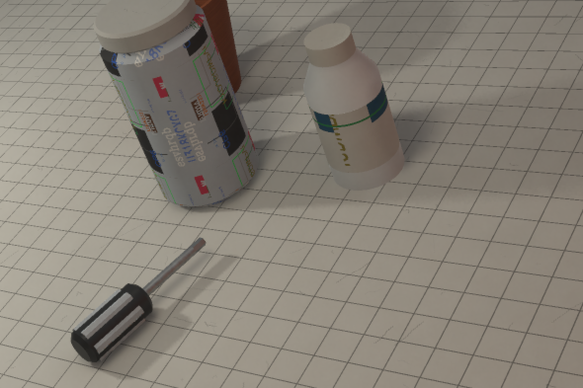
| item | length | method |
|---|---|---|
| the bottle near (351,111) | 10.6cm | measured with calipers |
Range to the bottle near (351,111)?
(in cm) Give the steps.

Real span ≈ 10.6 cm (from the question)
Endpoints: (322, 25), (376, 186)
Apparent span = √((376 − 322)² + (186 − 25)²) = 170 px
Focal length ≈ 1160 px
Depth = focal length × real span ÷ apparent span = 1160 × 10.6 ÷ 170 = 72.3 cm
